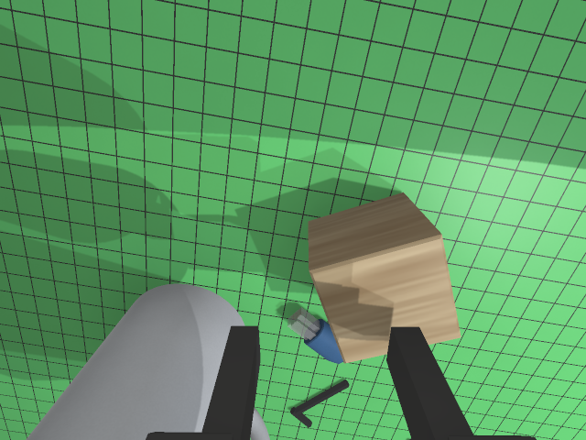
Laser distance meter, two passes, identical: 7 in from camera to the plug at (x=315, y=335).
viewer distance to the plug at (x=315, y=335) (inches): 7
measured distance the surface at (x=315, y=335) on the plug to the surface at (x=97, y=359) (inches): 4
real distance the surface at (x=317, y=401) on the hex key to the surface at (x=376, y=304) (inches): 5
